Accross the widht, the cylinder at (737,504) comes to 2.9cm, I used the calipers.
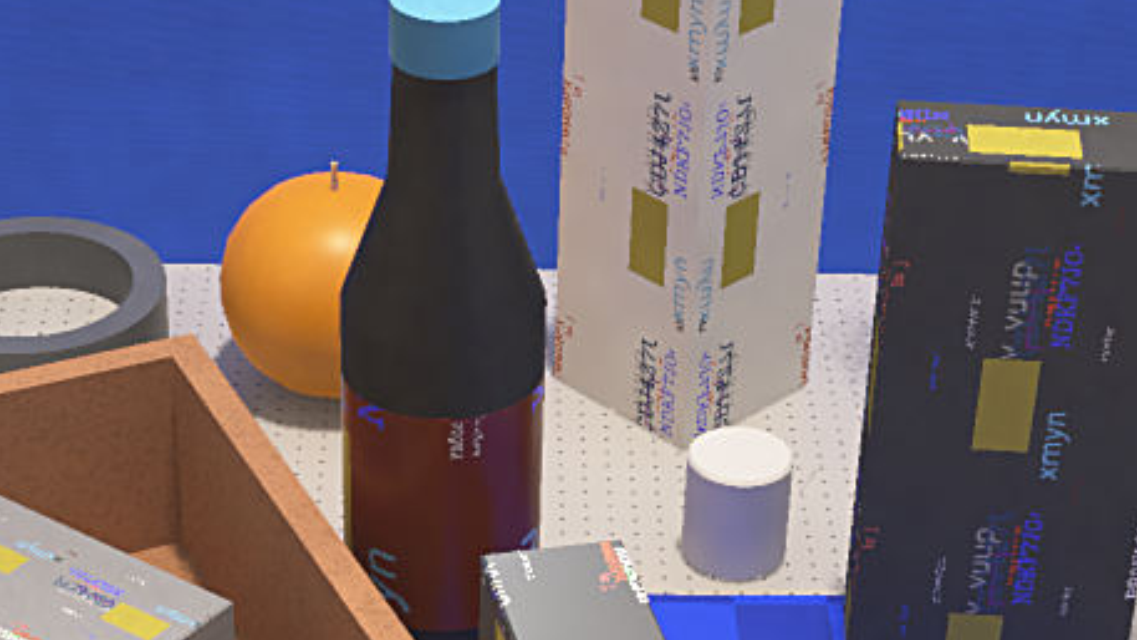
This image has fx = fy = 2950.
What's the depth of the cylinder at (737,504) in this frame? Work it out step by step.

Actual size = 2.9 cm (as stated)
Edges: (686, 498), (787, 508)
Size in the image = √((787 − 686)² + (508 − 498)²) = 101 px
Depth = focal length × actual size / size in the image = 2950 × 2.9 / 101 = 84.7 cm
